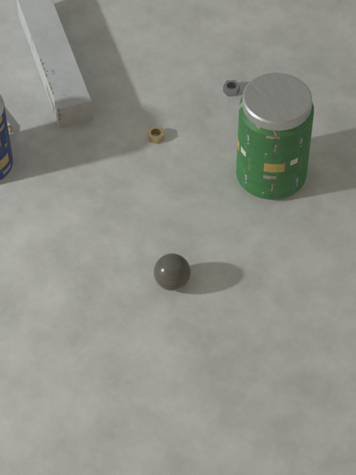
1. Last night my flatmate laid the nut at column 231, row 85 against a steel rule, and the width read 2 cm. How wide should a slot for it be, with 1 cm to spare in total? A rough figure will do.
3 cm
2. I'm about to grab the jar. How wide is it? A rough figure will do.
About 8 cm
